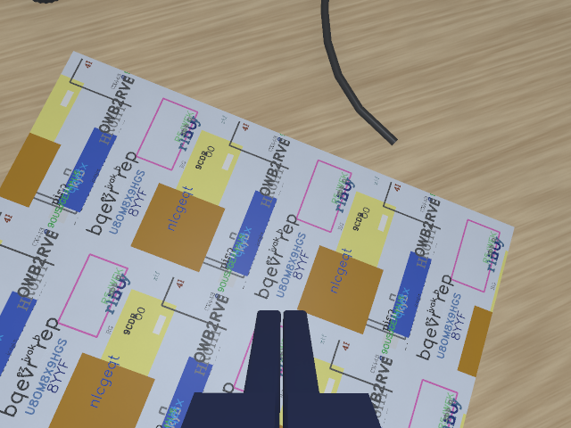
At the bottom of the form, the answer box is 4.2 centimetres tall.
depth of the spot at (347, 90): 28.7 centimetres
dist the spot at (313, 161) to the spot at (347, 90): 5.2 centimetres
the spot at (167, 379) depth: 24.7 centimetres
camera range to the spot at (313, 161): 28 centimetres
